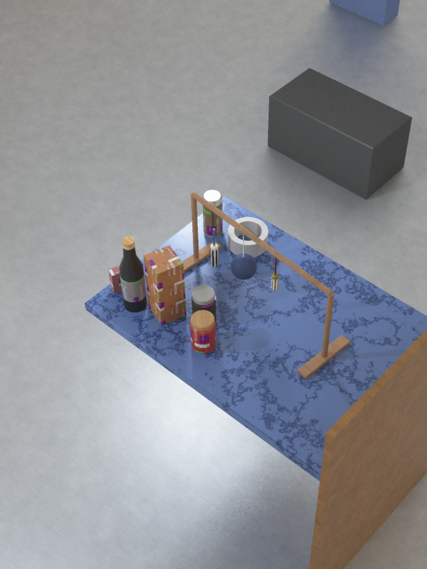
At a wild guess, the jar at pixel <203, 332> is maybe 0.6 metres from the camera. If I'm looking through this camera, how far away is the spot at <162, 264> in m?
about 2.3 metres
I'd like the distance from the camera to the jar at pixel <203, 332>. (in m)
about 2.3 metres
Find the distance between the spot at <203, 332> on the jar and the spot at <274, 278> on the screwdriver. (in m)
about 0.2 metres
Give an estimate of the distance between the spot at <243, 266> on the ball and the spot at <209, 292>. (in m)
about 0.1 metres
